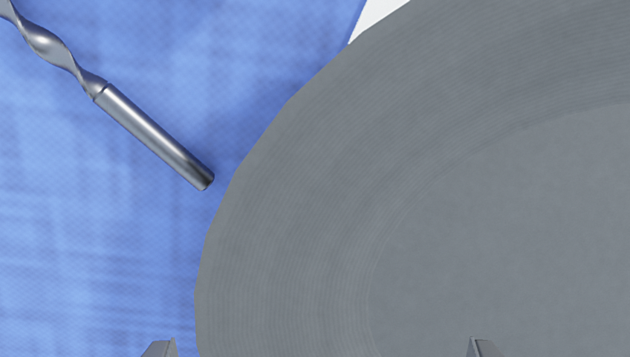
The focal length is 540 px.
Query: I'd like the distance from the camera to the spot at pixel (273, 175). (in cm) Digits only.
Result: 12.1
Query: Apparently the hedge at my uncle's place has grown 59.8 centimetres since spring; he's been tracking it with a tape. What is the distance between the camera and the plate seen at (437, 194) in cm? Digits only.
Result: 14.3
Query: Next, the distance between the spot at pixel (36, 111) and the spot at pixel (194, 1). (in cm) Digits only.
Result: 5.1
